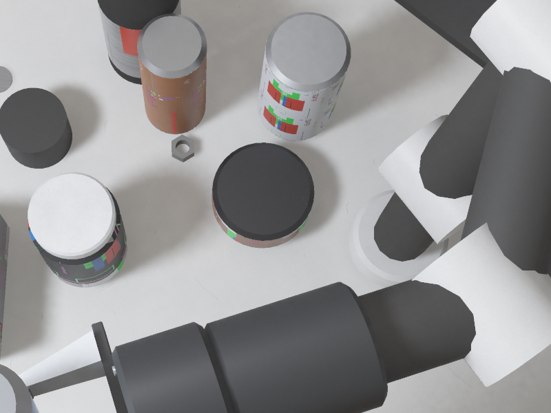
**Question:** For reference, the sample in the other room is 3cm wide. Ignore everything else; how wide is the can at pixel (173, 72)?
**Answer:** 5.1cm

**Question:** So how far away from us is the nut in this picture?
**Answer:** 92.6cm

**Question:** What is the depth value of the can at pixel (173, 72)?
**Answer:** 80.6cm

